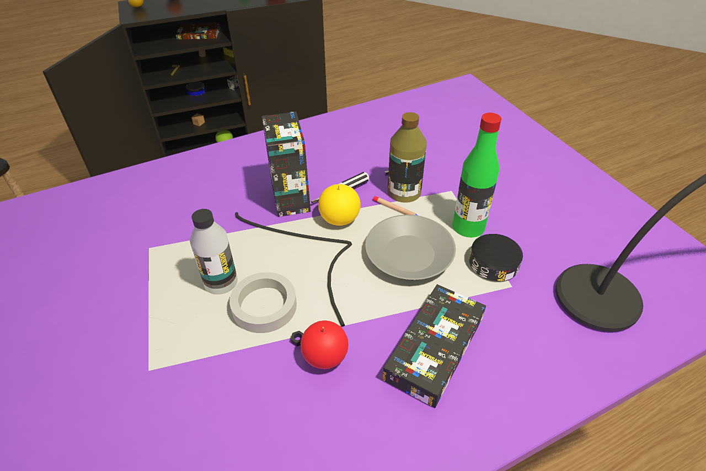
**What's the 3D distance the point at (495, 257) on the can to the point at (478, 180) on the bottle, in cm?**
13

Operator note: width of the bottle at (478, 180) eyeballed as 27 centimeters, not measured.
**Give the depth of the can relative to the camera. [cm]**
86

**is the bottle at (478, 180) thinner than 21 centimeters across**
Yes.

